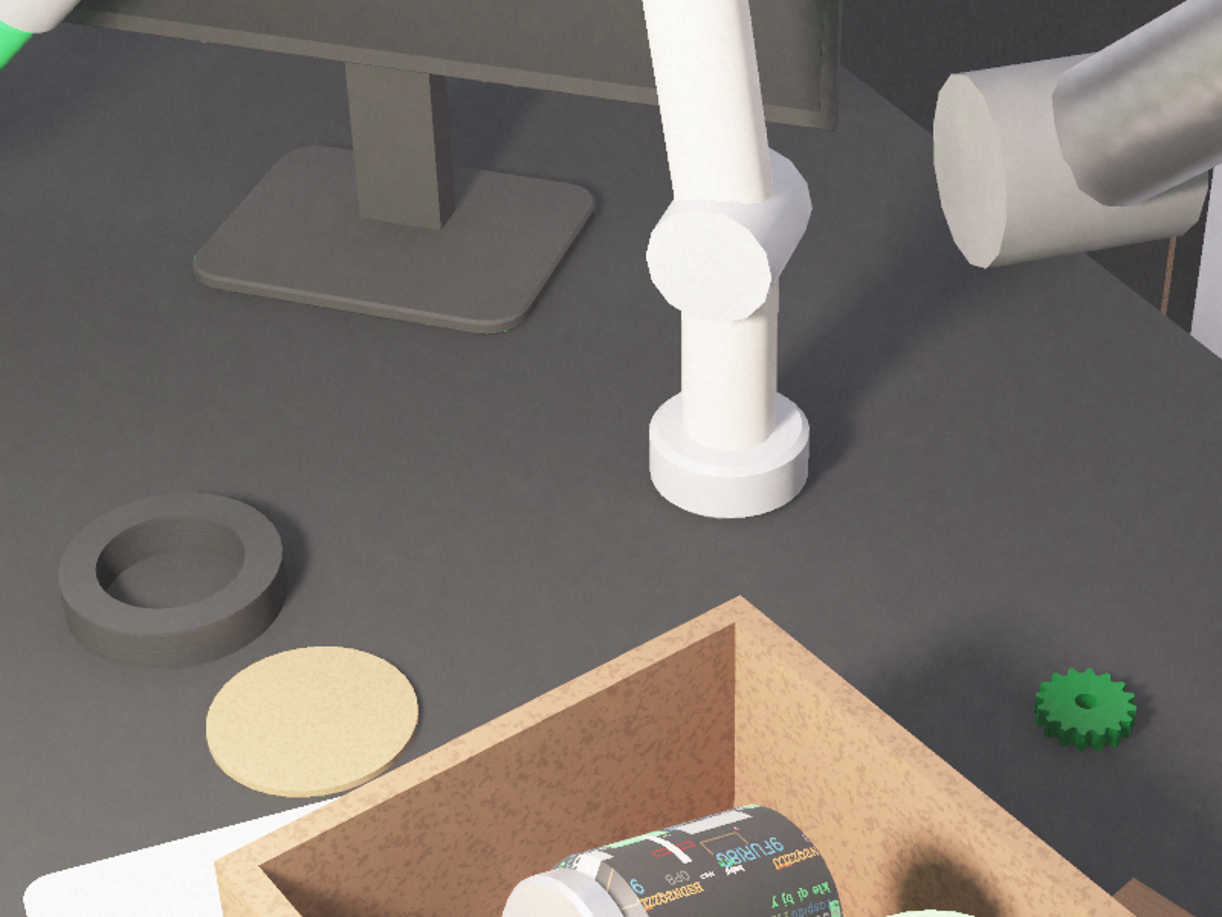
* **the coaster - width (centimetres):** 10.1
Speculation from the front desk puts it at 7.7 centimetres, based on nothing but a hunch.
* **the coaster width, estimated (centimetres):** 10.1
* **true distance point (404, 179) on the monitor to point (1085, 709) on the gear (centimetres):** 57.9
